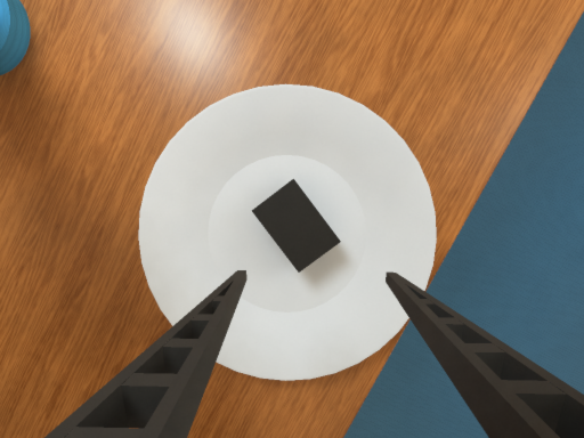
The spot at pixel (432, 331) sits 0.08 m from the camera.
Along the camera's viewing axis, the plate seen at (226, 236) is 0.246 m out.
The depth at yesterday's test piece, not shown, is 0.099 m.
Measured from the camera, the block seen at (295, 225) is 0.215 m away.
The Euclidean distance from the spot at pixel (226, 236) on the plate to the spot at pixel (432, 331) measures 0.2 m.
